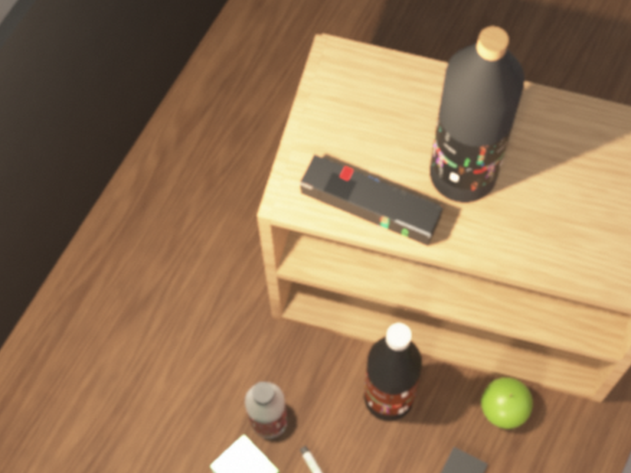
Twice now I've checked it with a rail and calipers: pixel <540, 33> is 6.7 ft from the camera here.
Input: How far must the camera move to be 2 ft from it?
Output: That comes to 4.7 ft.
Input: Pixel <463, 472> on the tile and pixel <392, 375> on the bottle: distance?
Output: I get 0.8 ft.
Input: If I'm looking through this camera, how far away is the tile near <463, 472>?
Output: That's 5.7 ft.
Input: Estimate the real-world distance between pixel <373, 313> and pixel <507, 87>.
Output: It comes to 2.1 ft.
